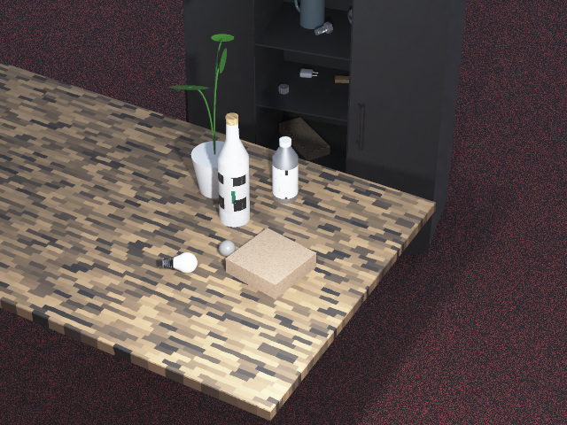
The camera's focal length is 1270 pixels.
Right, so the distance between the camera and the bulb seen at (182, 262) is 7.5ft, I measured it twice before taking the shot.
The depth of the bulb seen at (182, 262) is 7.5ft.
